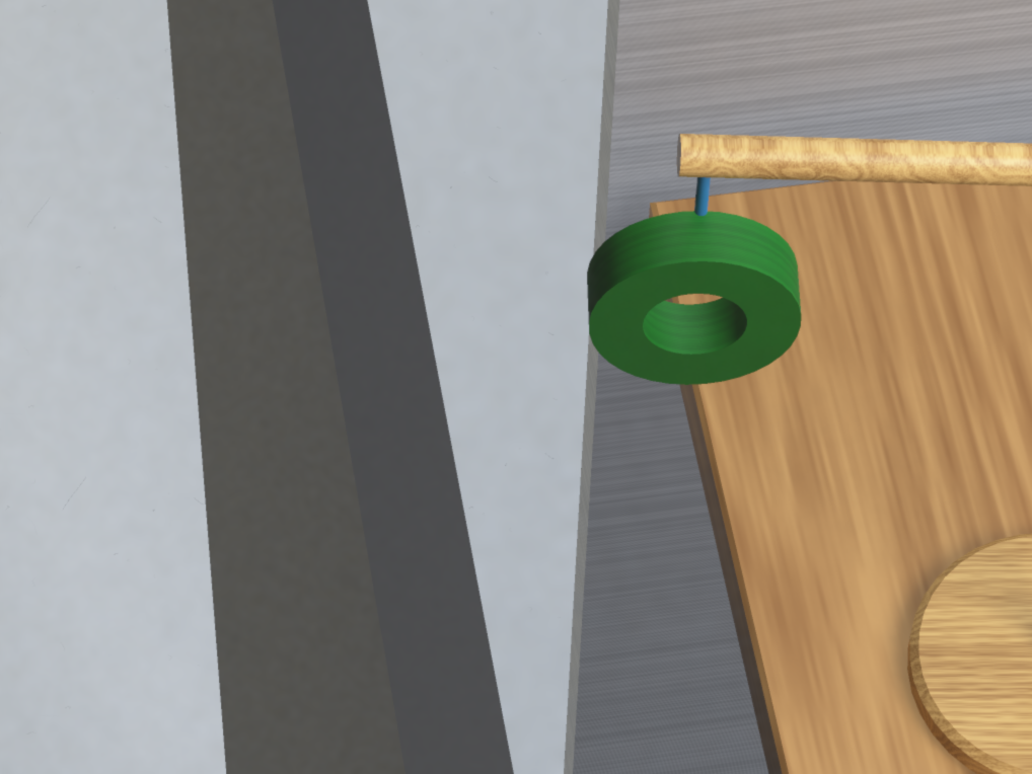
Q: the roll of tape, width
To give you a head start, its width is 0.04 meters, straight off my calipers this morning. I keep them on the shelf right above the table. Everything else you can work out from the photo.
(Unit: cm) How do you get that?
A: Physical size = 4.0 cm (as stated)
Answer: 4.0 cm
